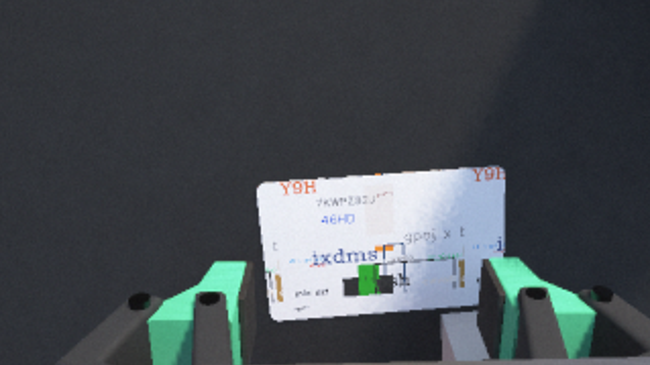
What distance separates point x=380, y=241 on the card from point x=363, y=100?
5.1 centimeters
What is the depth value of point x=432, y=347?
23.1 centimeters
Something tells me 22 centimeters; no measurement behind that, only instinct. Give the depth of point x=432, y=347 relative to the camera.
23.1 centimeters
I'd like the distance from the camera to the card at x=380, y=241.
21.4 centimeters
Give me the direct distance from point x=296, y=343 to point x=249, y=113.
9 centimeters
